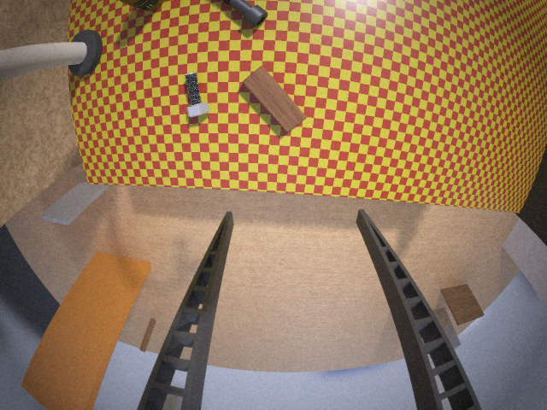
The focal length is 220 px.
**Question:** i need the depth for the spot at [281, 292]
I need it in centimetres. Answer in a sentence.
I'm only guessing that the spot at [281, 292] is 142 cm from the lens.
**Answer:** It's roughly 186.9cm from the lens.

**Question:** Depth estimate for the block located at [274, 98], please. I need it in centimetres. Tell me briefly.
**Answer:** 28.1cm or so.

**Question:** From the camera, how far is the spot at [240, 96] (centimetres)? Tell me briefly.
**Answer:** Around 30.1cm.

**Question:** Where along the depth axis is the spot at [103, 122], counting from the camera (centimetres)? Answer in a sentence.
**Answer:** I'd say 31.2cm.

